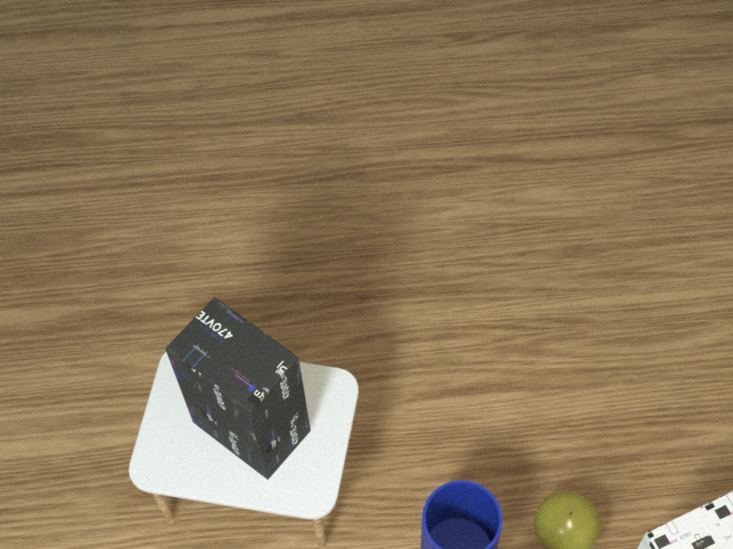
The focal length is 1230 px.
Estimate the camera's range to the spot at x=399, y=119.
150.3 cm

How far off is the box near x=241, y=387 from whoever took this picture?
100.9 cm

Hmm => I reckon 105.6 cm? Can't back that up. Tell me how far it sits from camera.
100.9 cm

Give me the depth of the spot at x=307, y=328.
136.4 cm

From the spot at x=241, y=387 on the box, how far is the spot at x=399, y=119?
58.6 cm

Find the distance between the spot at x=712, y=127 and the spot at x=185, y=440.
75.2 cm

